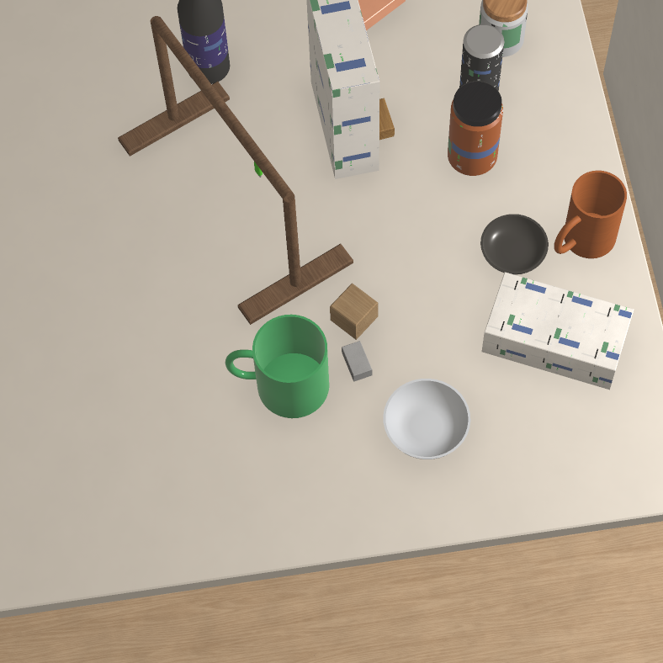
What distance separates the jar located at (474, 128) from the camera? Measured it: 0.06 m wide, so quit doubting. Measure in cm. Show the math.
Real span ≈ 6.0 cm (your figure)
Edge pixels: (449, 125), (499, 131)
Span in the image = sqrt((499 - 449)^2 + (131 - 125)^2) = 50 px
Focal length ≈ 1820 px
Depth = focal length * real span / span in the image = 1820 * 6.0 / 50 = 218.4 cm
